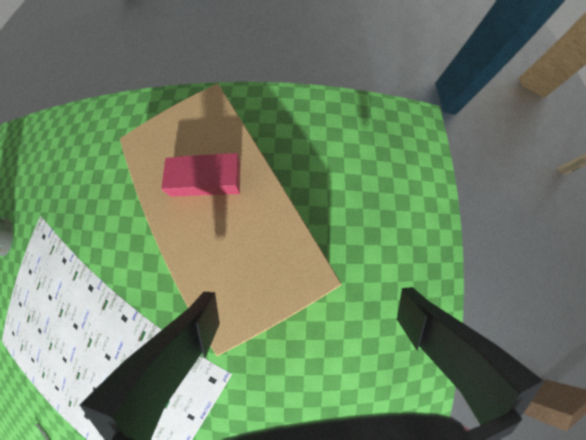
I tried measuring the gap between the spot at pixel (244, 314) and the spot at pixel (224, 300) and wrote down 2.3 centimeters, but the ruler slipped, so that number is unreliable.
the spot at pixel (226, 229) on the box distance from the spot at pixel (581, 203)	259 centimeters
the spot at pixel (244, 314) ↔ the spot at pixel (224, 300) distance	1.7 centimeters
